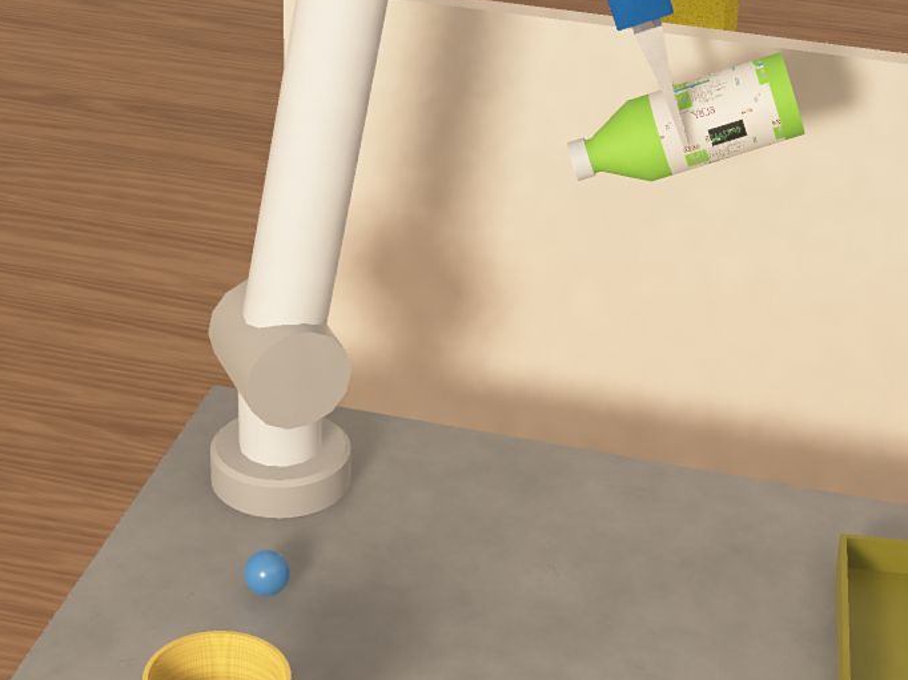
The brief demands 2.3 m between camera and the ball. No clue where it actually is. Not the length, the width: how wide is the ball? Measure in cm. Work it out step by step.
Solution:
Distance ≈ 166.6 cm
Endpoints: (250, 588), (282, 556)
Apparent span = √((282 - 250)² + (588 - 556)²) = 45 px
Focal length ≈ 2390 px
Physical span = distance × apparent span / focal length = 166.6 × 45 / 2390 = 3.1 cm
